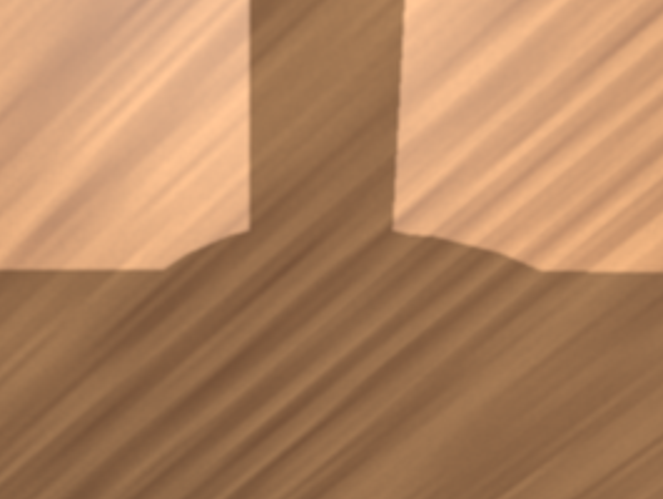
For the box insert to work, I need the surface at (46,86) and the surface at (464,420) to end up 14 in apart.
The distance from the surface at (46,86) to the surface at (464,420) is 2.2 in.
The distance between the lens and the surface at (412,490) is 5.4 in.
